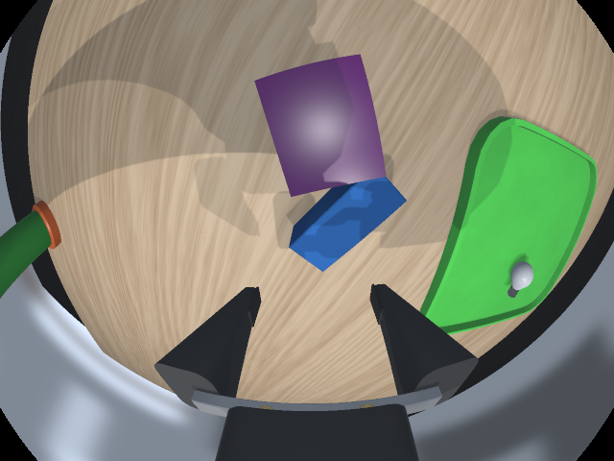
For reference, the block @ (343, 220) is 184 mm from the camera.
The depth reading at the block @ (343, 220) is 184 mm.
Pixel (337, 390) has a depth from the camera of 491 mm.
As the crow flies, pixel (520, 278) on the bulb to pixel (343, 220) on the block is 311 mm.
